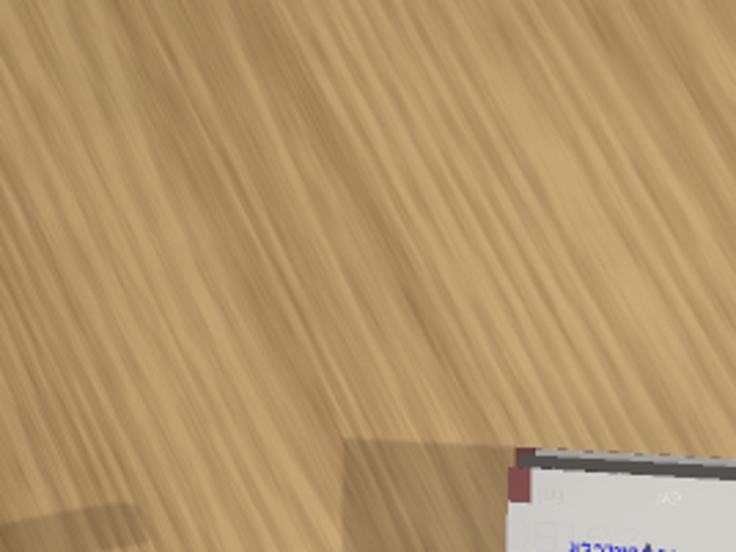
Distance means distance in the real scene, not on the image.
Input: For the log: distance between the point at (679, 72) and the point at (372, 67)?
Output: 3.4 inches.
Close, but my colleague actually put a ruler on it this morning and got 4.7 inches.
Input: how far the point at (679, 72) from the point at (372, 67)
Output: 4.7 inches.
